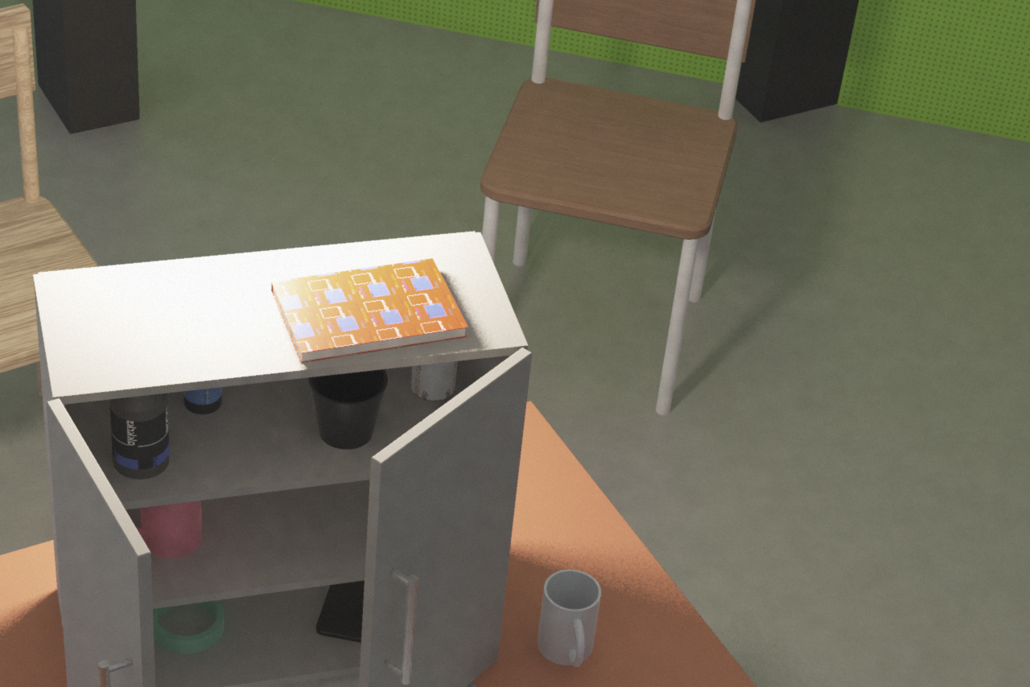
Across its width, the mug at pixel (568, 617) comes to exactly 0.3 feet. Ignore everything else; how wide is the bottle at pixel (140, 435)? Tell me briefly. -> 0.3 feet
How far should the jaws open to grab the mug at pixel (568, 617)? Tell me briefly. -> From what you told me, 0.3 feet.
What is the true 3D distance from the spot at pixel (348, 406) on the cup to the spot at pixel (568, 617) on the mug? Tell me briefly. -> 1.9 feet
